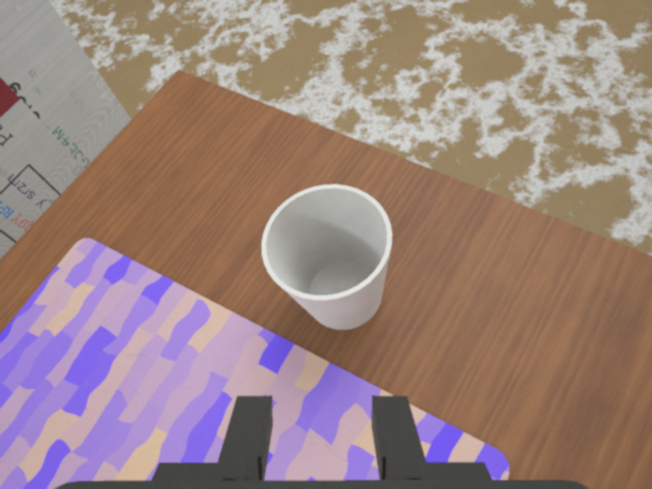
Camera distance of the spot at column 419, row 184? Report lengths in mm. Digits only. 468
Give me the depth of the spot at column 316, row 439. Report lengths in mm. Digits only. 377
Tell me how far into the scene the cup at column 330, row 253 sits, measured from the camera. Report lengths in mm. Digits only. 429
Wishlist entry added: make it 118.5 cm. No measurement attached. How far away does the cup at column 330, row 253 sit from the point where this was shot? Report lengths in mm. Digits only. 429
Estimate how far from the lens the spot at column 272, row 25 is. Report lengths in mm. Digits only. 1602
